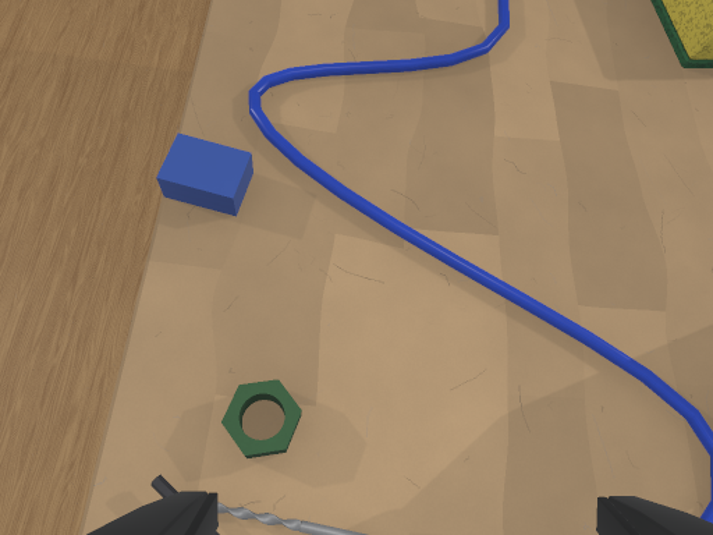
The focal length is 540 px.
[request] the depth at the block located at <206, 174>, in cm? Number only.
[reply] 23.4
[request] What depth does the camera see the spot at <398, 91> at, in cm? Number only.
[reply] 28.7
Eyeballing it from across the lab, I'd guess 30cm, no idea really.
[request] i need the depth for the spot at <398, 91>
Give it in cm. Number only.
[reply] 28.7
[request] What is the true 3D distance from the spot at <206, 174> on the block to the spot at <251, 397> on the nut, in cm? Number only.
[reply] 9.8
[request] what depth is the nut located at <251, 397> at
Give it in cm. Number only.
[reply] 20.2
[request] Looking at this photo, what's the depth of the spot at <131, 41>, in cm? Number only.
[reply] 135
